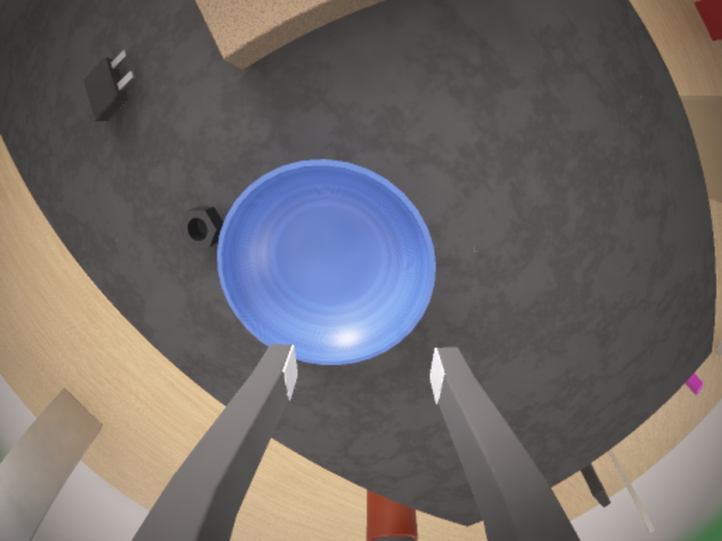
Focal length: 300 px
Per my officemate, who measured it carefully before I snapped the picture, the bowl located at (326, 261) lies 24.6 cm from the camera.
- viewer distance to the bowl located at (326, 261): 24.6 cm
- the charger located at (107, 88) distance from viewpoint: 17 cm
